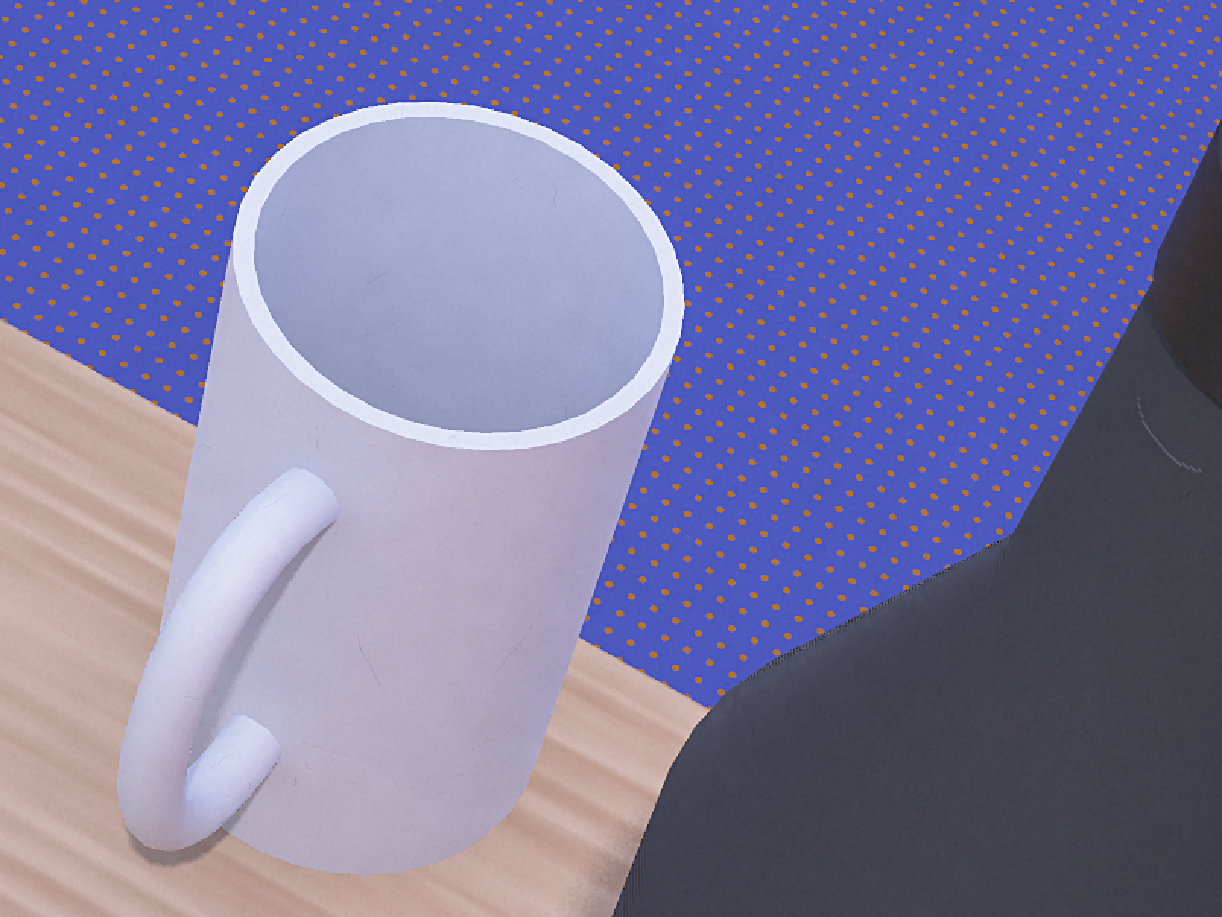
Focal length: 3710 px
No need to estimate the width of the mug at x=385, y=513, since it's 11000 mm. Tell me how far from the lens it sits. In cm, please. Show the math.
11000 mm can't be right, so I'll go by the picture.
Physical size ~ 6.4 cm
Opposite edges: (193, 450), (609, 541)
Size in pixels = sqrt((609 - 193)**2 + (541 - 450)**2) = 426 px
Depth = focal length * physical size / size in pixels = 3710 * 6.4 / 426 = 55.7 cm
